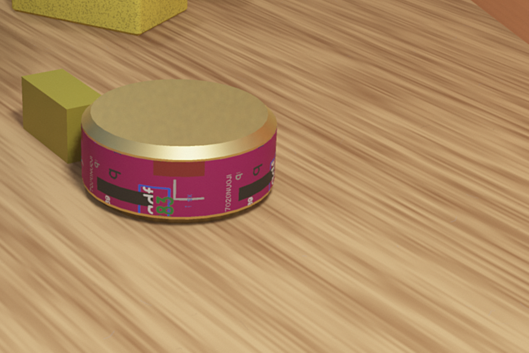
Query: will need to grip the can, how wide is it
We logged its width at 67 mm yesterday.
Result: 67 mm
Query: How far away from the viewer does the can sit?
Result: roughly 426 mm
